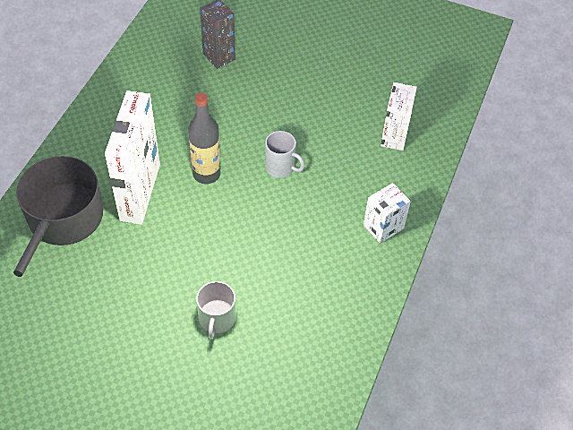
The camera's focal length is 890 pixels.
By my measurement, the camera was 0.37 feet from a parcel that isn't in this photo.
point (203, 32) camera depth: 8.4 feet
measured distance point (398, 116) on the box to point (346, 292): 1.6 feet
